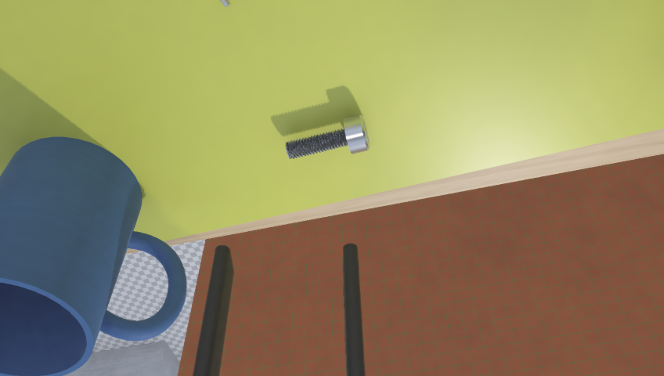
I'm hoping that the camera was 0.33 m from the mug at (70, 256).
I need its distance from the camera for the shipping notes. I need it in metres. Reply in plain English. Seen from the camera, the mug at (70, 256) lies at a depth of 0.275 m.
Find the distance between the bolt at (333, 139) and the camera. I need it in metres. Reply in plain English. Relative to the camera, the bolt at (333, 139) sits at a depth of 0.315 m.
